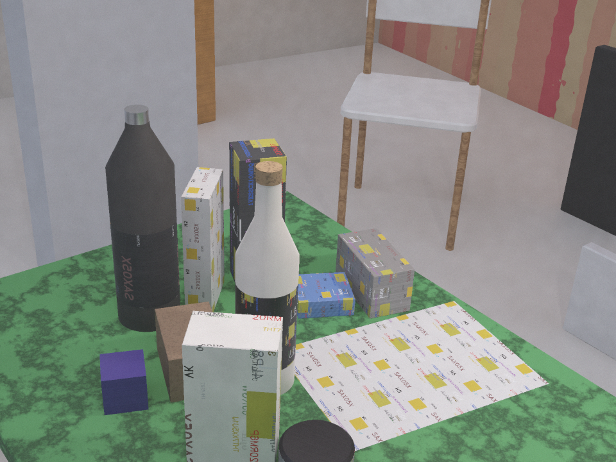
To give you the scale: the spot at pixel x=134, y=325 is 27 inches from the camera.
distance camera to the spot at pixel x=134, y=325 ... 27 inches
